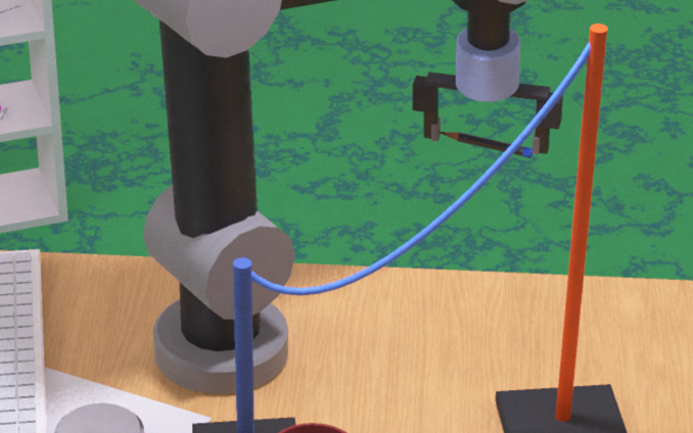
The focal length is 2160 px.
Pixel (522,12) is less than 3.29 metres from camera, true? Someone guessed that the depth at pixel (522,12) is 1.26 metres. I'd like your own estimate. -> no
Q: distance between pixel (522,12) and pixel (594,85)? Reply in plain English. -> My estimate is 2.87 metres.
